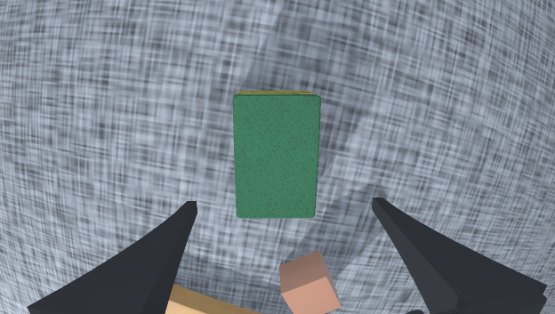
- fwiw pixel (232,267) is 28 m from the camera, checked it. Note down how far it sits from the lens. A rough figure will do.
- Roughly 28 cm. The 28 m figure must have the wrong number or unit.
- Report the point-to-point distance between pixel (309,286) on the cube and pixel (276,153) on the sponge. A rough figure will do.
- 12 cm
